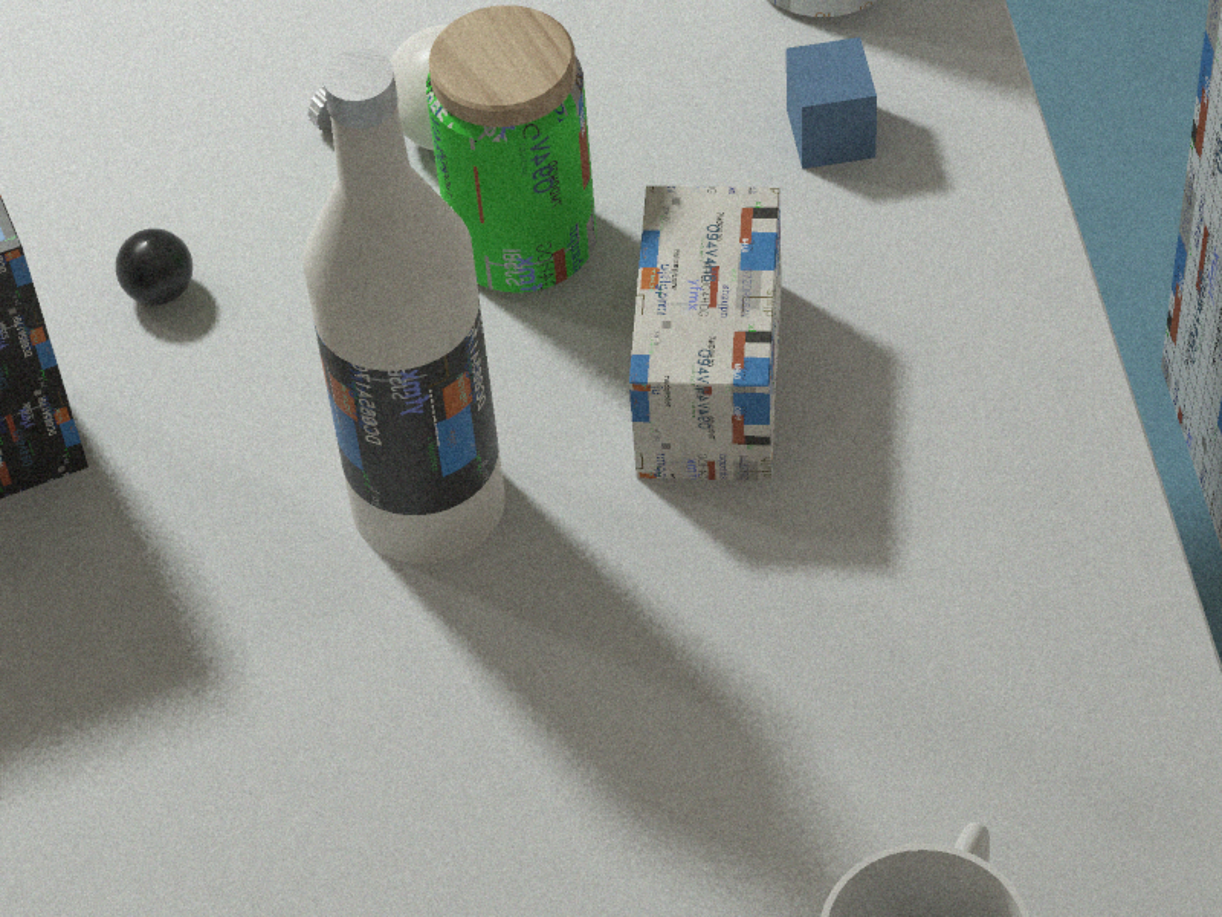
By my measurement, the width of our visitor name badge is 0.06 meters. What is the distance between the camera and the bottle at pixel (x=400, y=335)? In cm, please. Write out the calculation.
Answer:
Actual size ≈ 7.4 cm
Edge pixels: (314, 317), (477, 294)
Size in the image = sqrt((477 - 314)^2 + (317 - 294)^2) = 165 px
Focal length ≈ 3250 px
Depth = focal length * actual size / size in the image = 3250 * 7.4 / 165 = 145.8 cm
